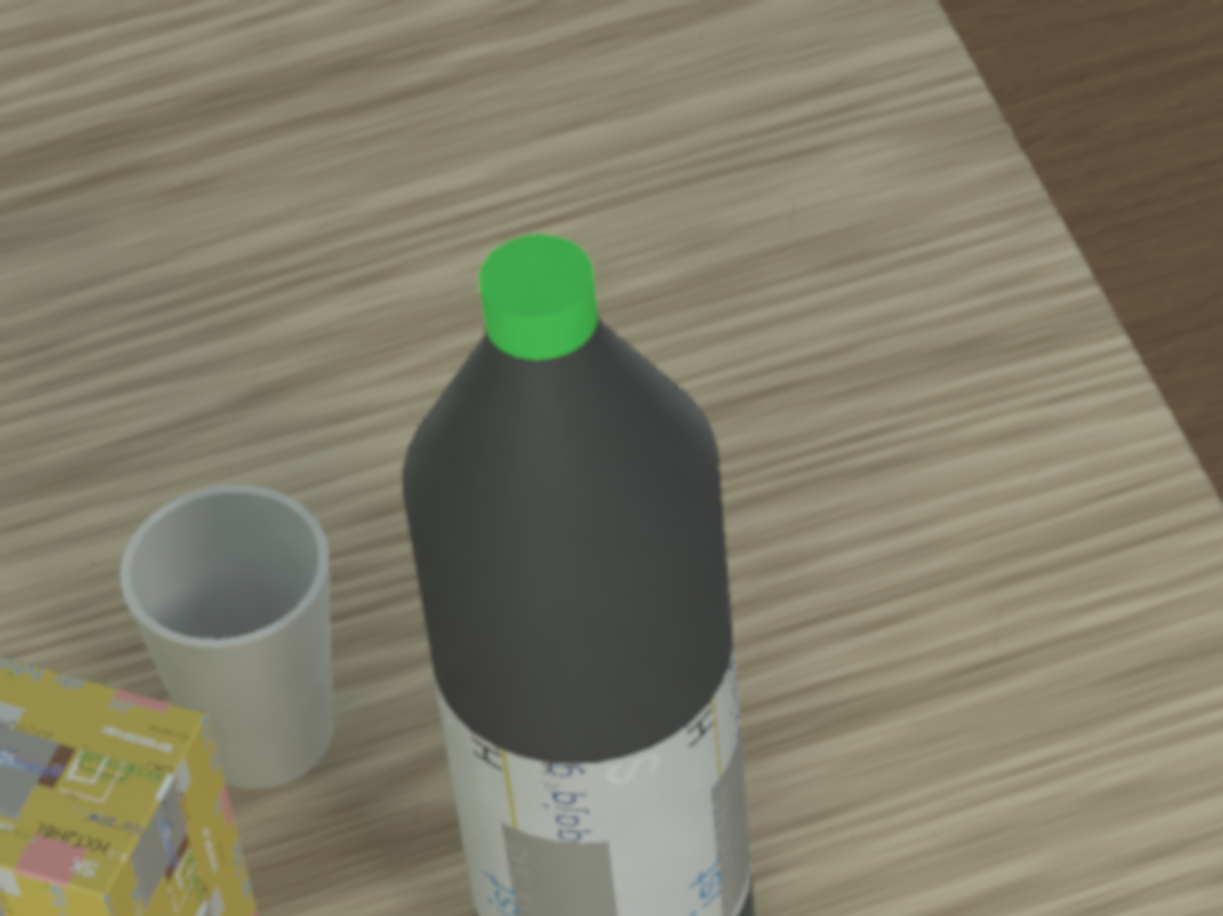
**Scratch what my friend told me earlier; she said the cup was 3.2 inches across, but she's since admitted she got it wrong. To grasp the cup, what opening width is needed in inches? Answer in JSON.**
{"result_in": 2.4}

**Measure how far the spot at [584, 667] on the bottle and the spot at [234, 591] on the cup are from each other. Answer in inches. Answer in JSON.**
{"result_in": 10}

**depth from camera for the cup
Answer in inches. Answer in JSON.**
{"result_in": 52.5}

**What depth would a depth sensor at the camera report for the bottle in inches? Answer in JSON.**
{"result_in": 43.8}

